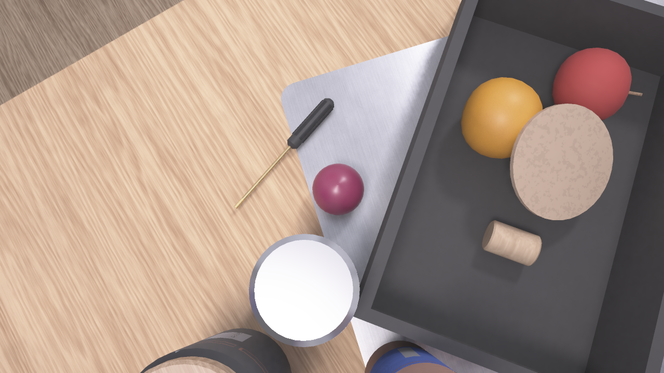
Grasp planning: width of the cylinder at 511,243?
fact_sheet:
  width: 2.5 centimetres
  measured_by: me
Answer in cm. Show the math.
Physical span = 2.5 cm (your figure)
Answer: 2.5 cm
